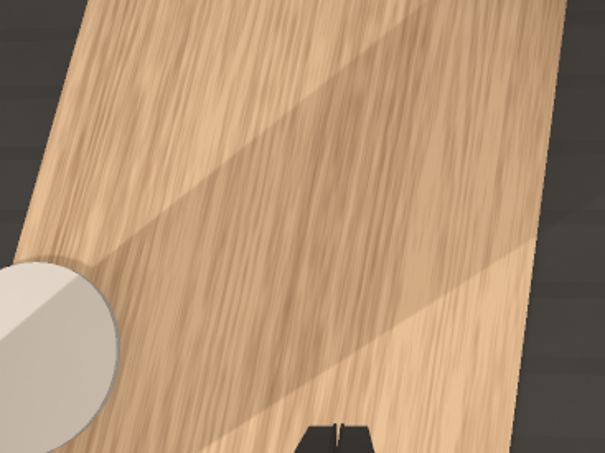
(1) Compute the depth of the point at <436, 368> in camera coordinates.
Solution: 0.26m
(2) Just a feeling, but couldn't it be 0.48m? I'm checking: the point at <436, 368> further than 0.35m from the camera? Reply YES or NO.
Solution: NO
